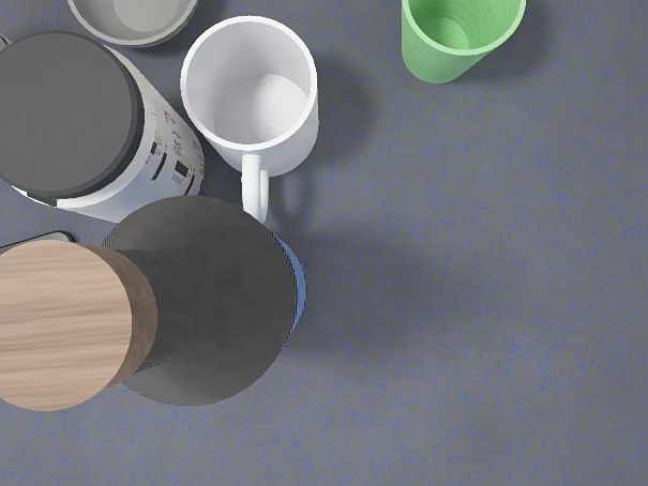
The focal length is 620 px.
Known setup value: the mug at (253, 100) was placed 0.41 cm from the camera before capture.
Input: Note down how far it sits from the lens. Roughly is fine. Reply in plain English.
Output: 0.41 cm can't be right. It looks like about 0.41 m.
